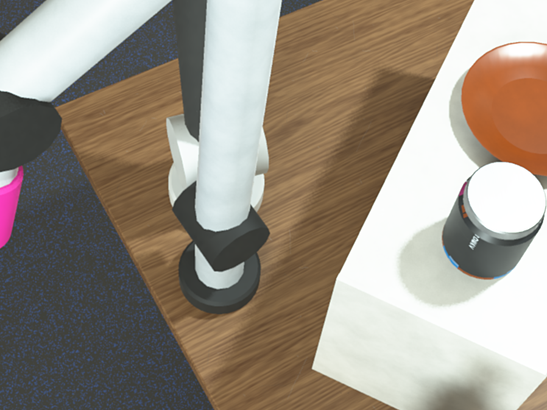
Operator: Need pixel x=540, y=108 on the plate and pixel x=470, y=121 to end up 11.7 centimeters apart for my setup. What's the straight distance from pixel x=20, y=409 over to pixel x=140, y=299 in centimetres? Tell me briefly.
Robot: Straight line: 29.6 centimeters.
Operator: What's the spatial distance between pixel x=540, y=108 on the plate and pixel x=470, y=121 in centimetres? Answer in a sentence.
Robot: I'd say 9.7 centimeters.
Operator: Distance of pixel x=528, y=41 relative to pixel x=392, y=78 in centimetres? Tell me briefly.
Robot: Looks like 35.7 centimeters.
